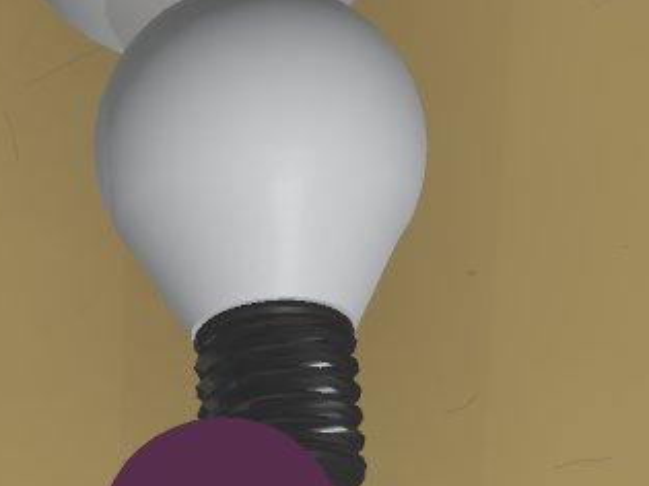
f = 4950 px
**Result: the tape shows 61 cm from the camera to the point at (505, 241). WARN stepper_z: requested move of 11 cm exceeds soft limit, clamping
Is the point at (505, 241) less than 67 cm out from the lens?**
yes

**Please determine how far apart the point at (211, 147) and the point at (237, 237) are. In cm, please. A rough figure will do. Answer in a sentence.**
I get 1 cm.

